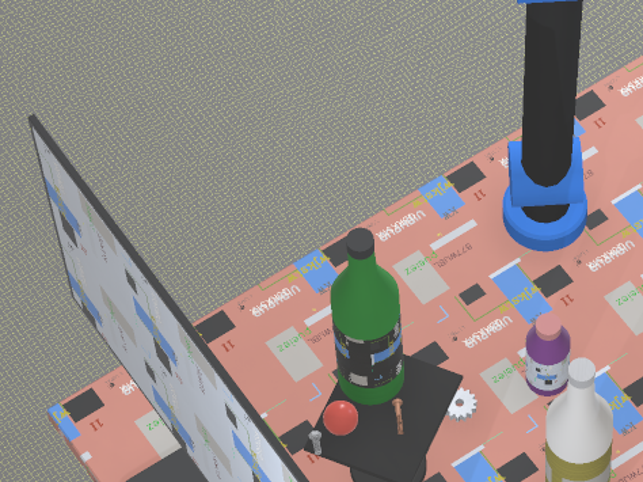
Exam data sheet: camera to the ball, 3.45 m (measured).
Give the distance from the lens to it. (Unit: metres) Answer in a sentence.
The depth of the ball is 3.45 m.
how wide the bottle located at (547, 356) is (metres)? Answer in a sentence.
For the bottle located at (547, 356), the width is 0.05 m.
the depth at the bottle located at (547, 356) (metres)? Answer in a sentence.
The camera sees the bottle located at (547, 356) at a depth of 3.59 m.
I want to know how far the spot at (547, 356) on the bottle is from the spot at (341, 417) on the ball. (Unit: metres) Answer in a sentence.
As the crow flies, the spot at (547, 356) on the bottle to the spot at (341, 417) on the ball is 0.28 m.
